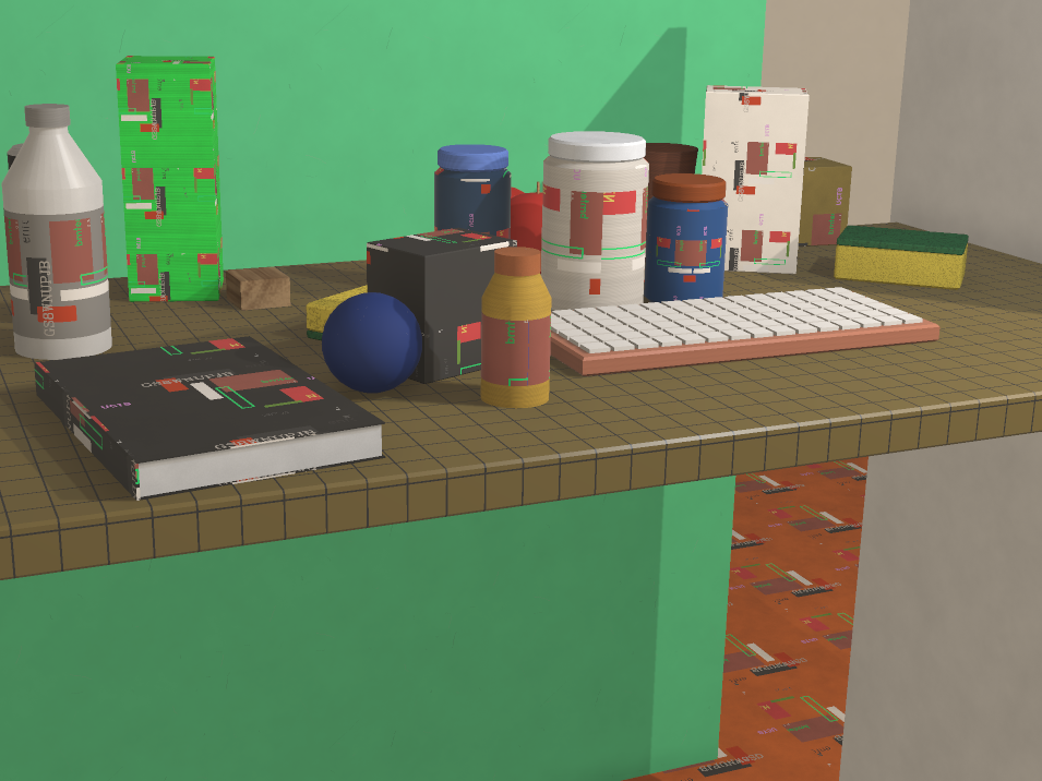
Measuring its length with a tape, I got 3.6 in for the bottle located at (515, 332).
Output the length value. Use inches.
Using the given value, 3.6 in.
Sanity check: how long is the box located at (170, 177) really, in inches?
6.8 in end to end.
